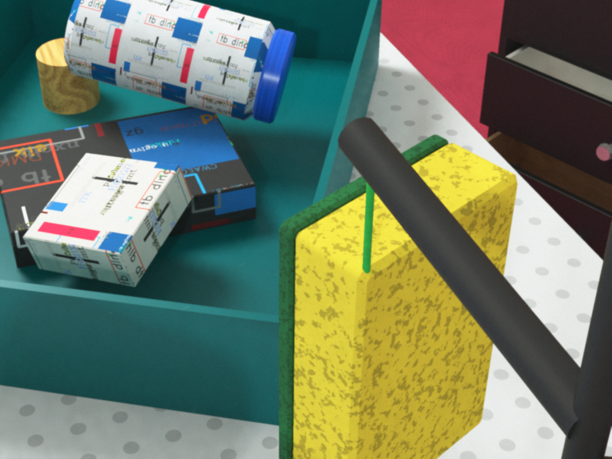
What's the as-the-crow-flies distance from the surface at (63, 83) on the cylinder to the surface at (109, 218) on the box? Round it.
0.22 m

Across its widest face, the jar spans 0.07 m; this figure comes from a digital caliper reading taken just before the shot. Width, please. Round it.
0.07 m

